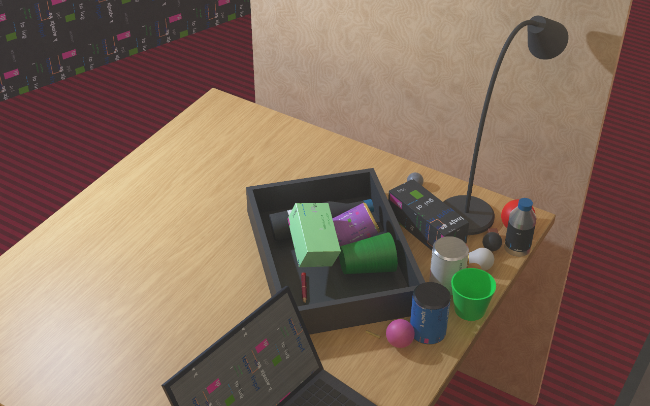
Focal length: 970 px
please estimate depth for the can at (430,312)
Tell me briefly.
Estimated at 1.88 m.

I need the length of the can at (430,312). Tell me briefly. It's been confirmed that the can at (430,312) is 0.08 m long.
0.08 m end to end.

